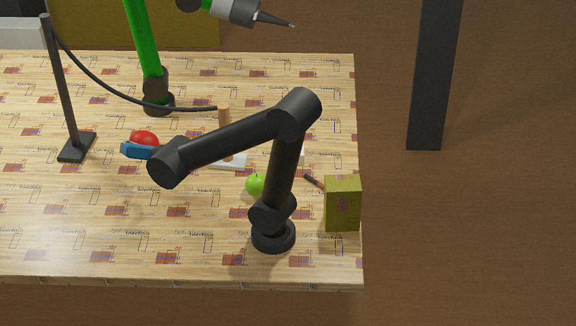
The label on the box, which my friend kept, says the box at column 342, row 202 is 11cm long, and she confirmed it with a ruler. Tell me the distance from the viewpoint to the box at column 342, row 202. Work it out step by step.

True span: about 11.0 cm, as given
Edges: (343, 174), (343, 231)
Span in pixels = 231 - 174 = 57 px
Focal length: about 750 px
Distance = focal length * true span / span in pixels = 750 * 11.0 / 57 = 144.7 cm
